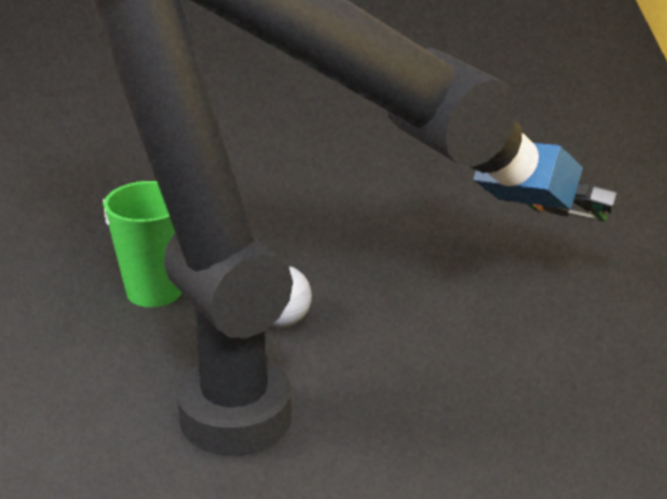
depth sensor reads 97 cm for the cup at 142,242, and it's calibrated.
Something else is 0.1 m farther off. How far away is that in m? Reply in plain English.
Going by the figure you gave, it's 1.07 m.
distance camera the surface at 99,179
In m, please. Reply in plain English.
The depth is 1.225 m.
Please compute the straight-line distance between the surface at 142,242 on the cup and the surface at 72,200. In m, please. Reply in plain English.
I get 0.245 m.
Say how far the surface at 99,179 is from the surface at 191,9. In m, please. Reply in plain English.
Straight line: 0.55 m.
